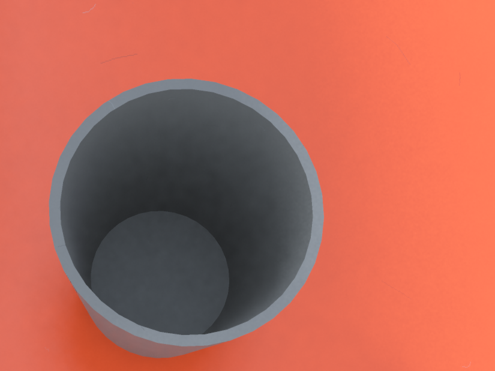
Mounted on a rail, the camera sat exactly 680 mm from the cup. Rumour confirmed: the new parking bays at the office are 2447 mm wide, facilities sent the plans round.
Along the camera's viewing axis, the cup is 680 mm out.
